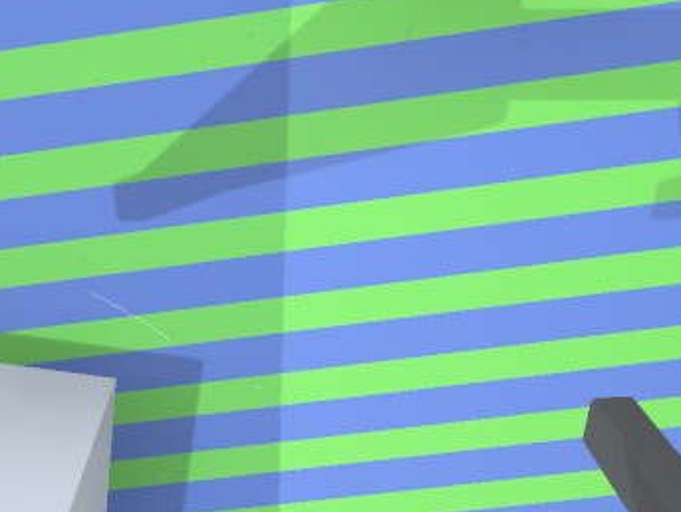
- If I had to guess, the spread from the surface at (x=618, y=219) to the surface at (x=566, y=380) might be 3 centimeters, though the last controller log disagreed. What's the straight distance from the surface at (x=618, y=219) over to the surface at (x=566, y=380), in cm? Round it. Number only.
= 4
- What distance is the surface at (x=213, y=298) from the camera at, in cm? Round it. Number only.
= 16
